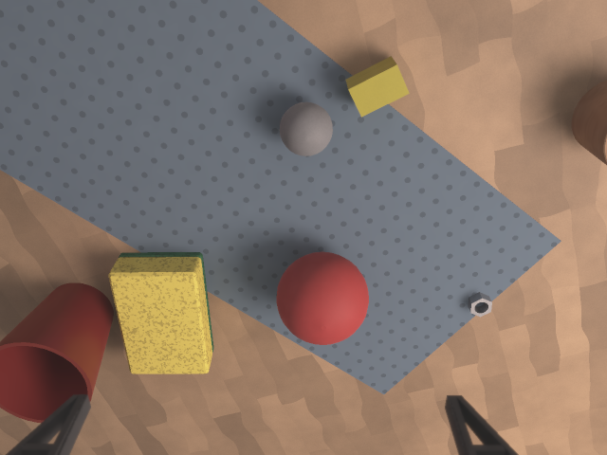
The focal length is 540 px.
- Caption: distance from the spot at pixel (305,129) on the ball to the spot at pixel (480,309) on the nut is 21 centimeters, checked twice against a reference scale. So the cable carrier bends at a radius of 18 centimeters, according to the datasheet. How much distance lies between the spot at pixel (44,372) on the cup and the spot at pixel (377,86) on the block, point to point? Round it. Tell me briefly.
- It comes to 32 centimeters.
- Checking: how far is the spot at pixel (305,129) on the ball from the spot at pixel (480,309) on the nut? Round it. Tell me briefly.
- It comes to 21 centimeters.
